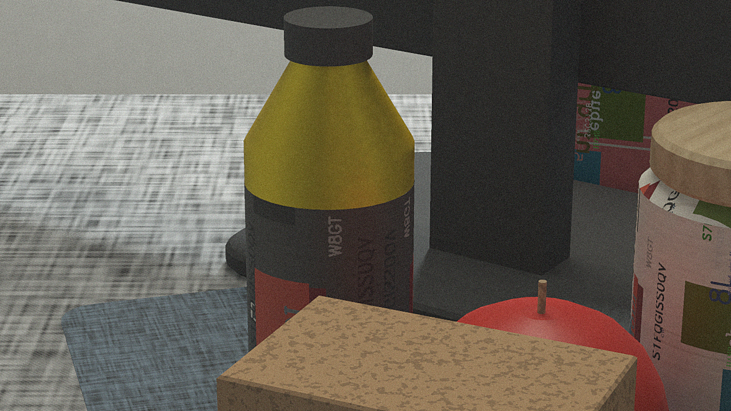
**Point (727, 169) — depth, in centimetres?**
About 52.1cm.

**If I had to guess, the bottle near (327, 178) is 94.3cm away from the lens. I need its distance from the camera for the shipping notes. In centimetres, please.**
About 55.8cm.

